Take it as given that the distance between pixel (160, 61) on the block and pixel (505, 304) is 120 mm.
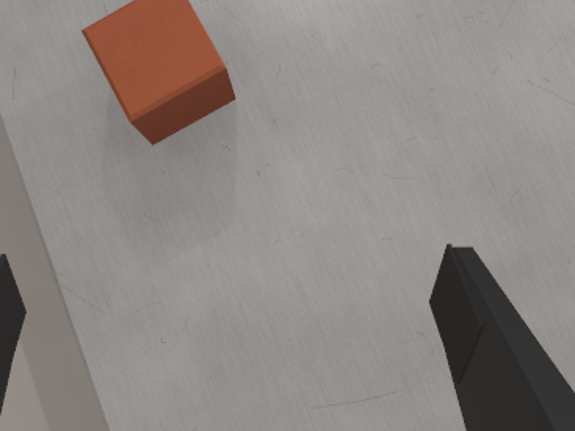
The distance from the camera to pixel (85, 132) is 211 mm.
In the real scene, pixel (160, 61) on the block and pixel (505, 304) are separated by 120 mm, point to point.
